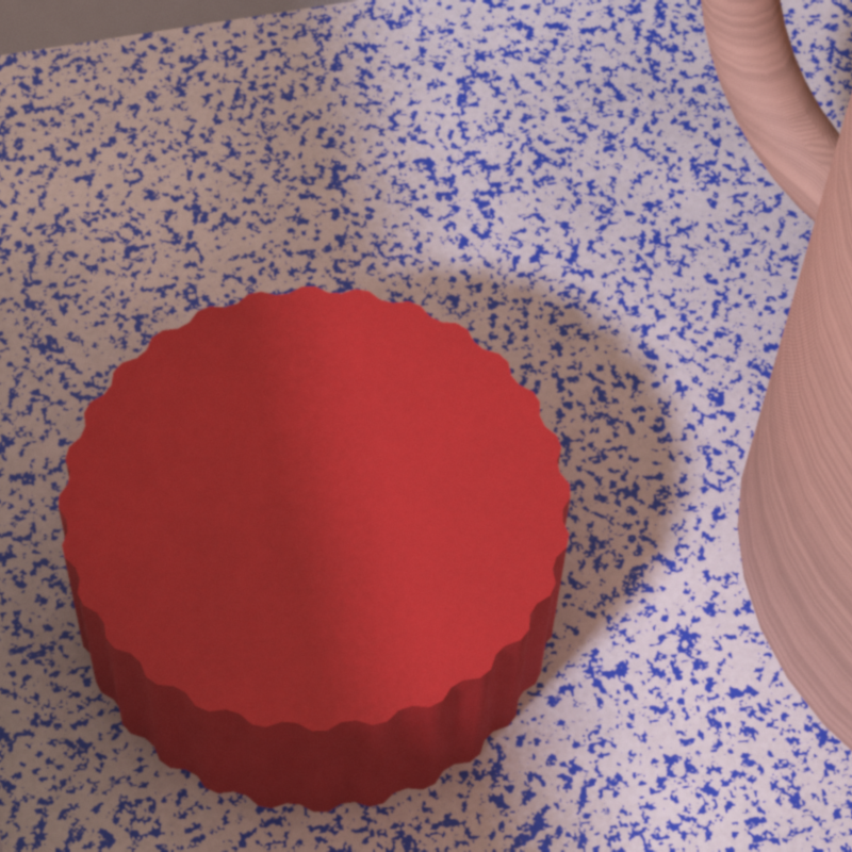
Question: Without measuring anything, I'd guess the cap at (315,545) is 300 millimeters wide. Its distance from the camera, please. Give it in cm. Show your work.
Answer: Physical size ≈ 5.8 cm
Edges: (69, 579), (566, 518)
Apparent size = √((566 - 69)² + (579 - 518)²) = 501 px
Focal length ≈ 2360 px
Distance from the camera = focal length · physical size / apparent size = 2360 · 5.8 / 501 = 27.3 cm
